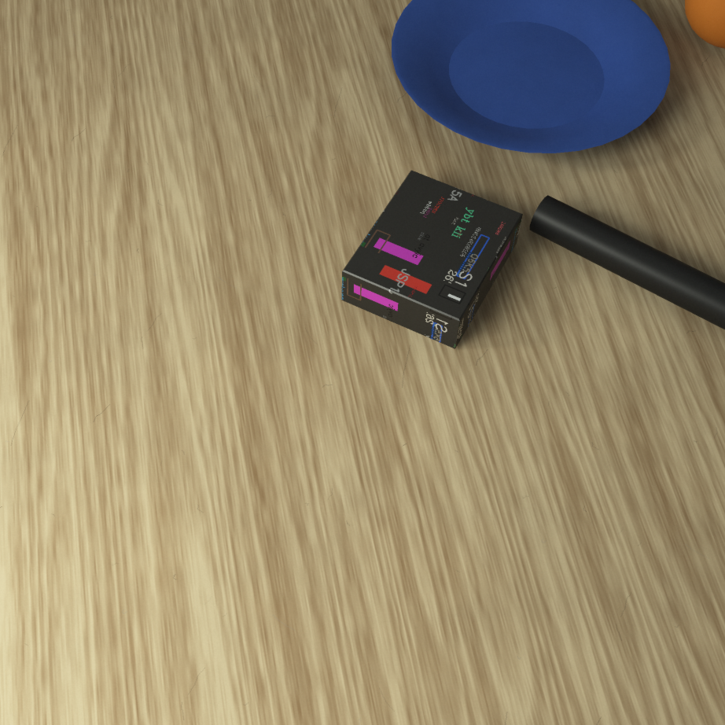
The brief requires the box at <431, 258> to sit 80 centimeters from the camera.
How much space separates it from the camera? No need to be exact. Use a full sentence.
The camera is separated from the box at <431, 258> by 69 centimeters.
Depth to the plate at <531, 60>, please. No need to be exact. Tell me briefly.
The plate at <531, 60> is at a depth of 83 centimeters.
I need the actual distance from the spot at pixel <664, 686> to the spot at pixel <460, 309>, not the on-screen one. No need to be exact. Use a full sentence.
The direct distance between the spot at pixel <664, 686> and the spot at pixel <460, 309> works out to 23 centimeters.
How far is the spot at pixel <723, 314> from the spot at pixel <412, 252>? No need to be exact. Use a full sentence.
As the crow flies, the spot at pixel <723, 314> to the spot at pixel <412, 252> is 19 centimeters.
